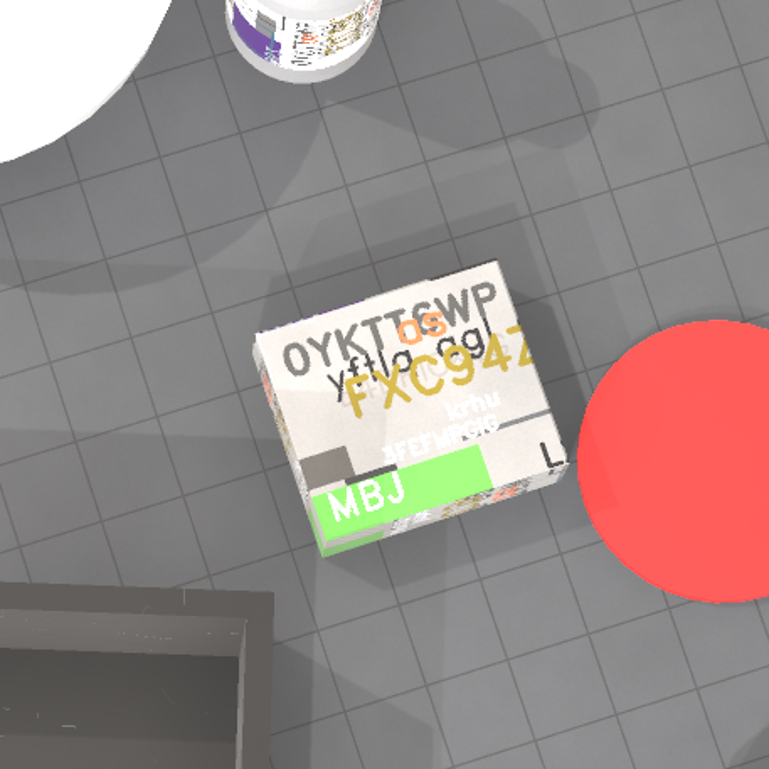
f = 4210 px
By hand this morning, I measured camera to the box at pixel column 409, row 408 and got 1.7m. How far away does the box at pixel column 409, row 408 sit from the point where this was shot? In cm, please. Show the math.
Depth ≈ 170.0 cm (from the question)
So the depth is 170.0 cm.
